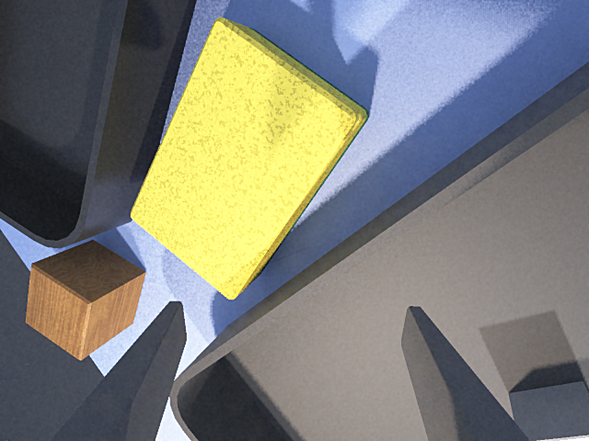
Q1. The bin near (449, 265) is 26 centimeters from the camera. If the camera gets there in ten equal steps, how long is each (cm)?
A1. That comes to 2.6 cm.

